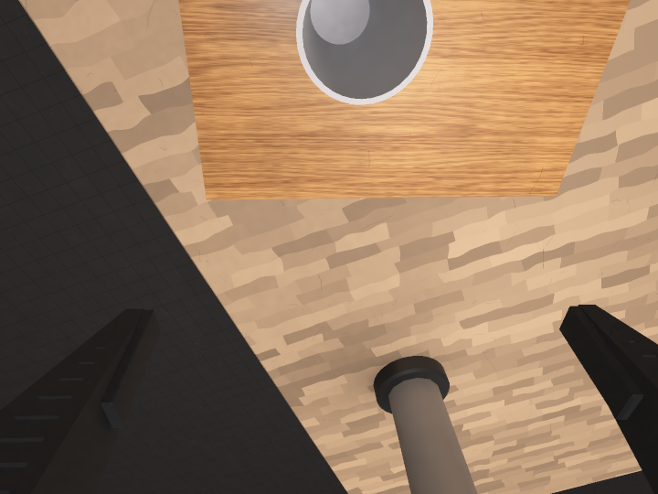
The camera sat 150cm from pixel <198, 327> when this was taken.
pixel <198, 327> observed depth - 150cm
